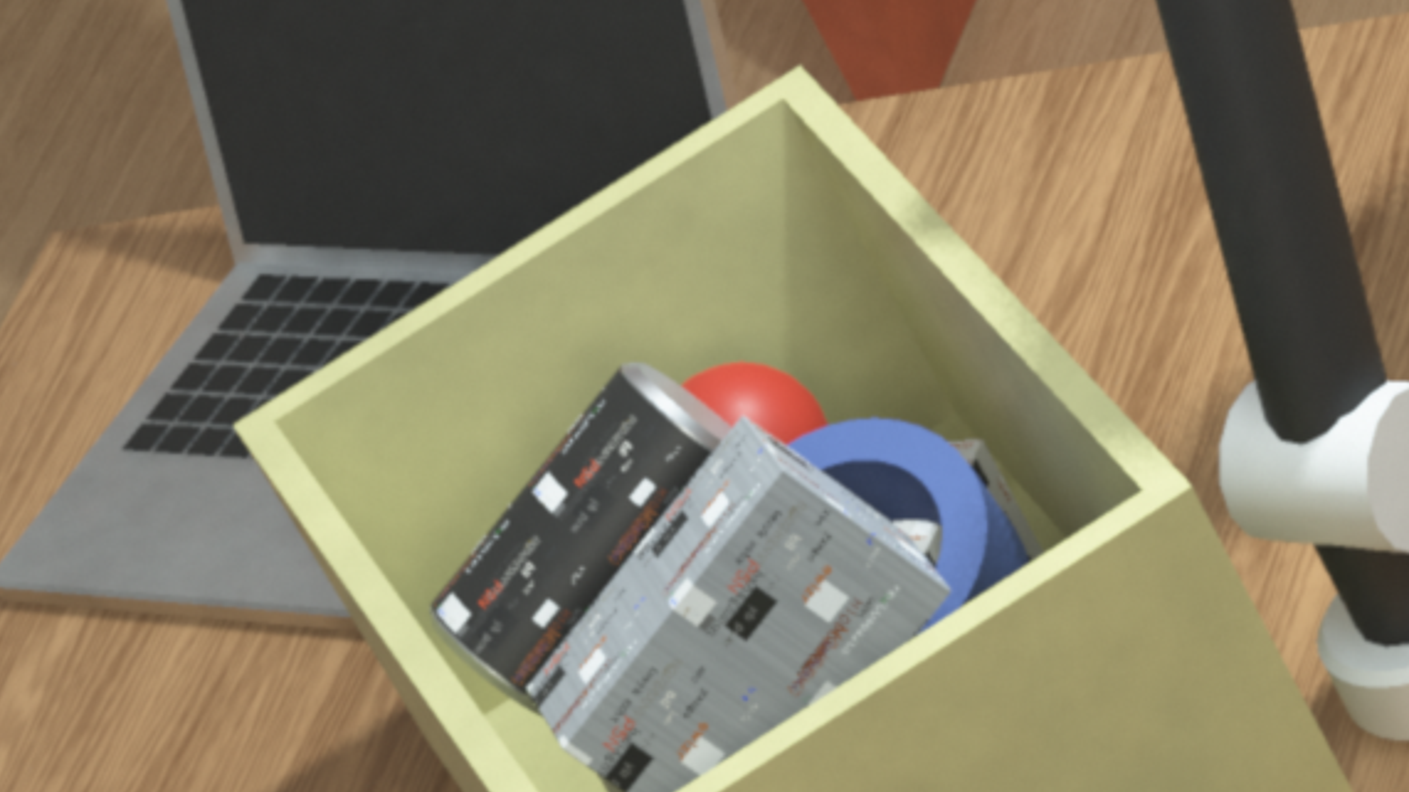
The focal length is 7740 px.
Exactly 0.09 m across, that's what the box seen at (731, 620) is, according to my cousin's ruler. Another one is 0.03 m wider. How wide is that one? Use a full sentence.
That would be 0.12 m.
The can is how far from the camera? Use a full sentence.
Relative to the camera, the can sits at a depth of 3 m.
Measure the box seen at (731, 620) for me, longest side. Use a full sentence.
The span of the box seen at (731, 620) along its longest direction is 0.14 m.
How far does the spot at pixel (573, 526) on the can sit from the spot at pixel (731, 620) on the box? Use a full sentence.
The vector from the spot at pixel (731, 620) on the box to the spot at pixel (573, 526) on the can has a length of 0.12 m.
